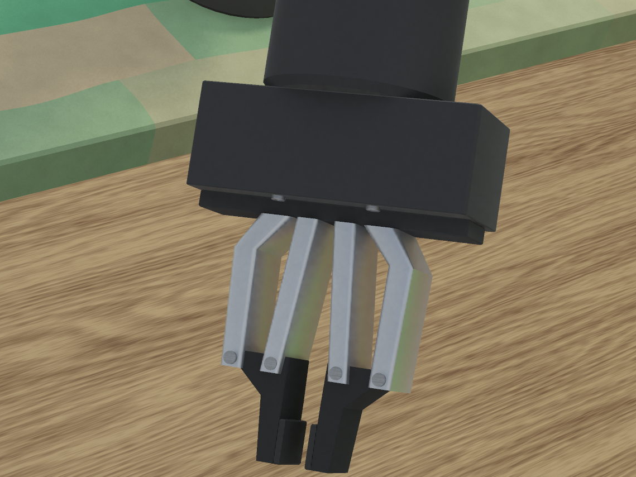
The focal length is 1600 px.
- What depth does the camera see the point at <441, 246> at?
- 230.5cm
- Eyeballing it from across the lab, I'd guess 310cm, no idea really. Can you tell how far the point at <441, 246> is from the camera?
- 230.5cm
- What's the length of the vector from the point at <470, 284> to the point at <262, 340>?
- 171.7cm
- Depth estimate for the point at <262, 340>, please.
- 55.9cm
